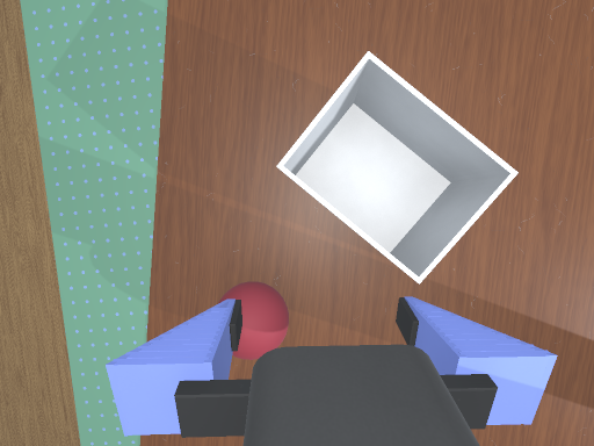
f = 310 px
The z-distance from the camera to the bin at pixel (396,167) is 24.9 centimetres.
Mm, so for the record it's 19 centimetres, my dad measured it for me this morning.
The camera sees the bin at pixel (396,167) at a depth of 19 centimetres.
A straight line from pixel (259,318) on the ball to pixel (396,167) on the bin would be 11.8 centimetres long.
